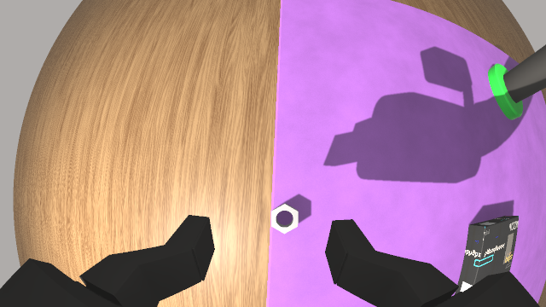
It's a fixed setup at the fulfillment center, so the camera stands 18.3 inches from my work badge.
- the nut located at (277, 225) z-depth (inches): 5.3
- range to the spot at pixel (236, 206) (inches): 31.3
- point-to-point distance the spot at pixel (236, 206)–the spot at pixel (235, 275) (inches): 12.4
